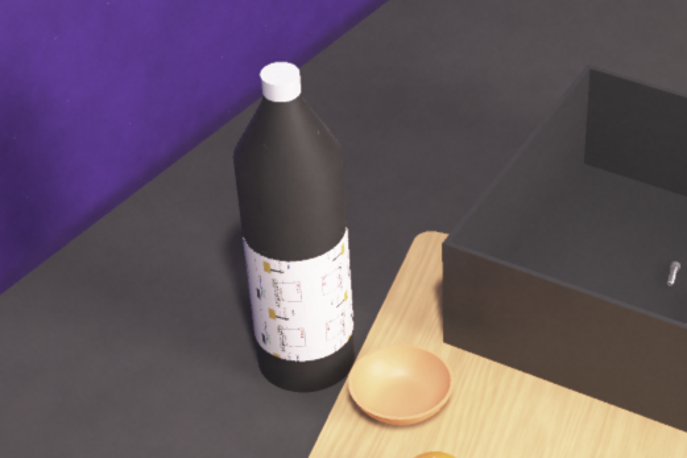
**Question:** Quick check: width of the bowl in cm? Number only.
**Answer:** 9

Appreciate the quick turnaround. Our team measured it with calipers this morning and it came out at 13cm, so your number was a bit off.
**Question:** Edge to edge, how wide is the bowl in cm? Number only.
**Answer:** 13

